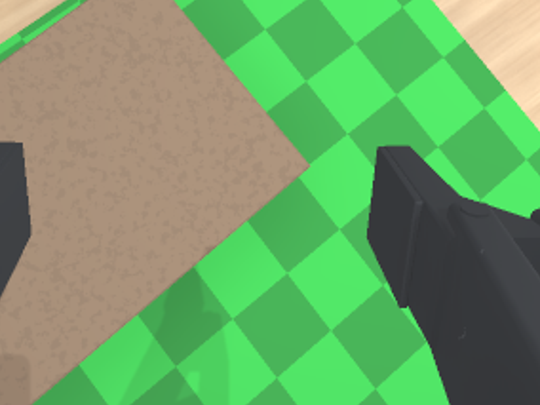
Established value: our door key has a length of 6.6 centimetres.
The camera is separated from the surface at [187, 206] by 24.4 centimetres.
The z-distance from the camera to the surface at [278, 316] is 29.1 centimetres.
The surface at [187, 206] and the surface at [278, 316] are 7.7 centimetres apart.
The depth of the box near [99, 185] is 23.7 centimetres.
